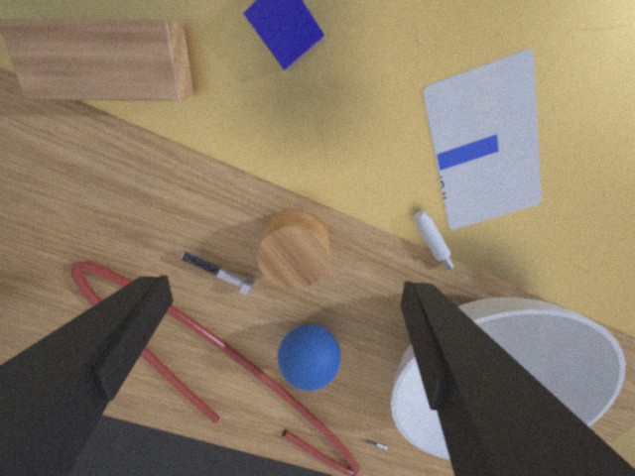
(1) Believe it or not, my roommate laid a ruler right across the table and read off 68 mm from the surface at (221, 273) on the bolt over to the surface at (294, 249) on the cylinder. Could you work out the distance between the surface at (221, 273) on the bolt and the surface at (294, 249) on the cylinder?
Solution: 68 mm
